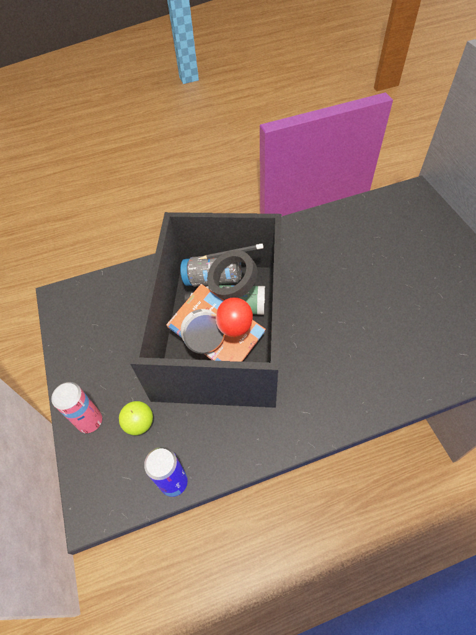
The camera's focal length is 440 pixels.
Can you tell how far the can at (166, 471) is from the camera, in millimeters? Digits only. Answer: 706
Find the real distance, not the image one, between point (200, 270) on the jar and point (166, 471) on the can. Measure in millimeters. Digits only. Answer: 437
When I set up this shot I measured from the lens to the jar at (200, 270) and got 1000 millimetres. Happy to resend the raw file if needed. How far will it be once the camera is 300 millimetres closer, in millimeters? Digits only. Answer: 700
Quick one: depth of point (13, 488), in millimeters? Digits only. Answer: 1258
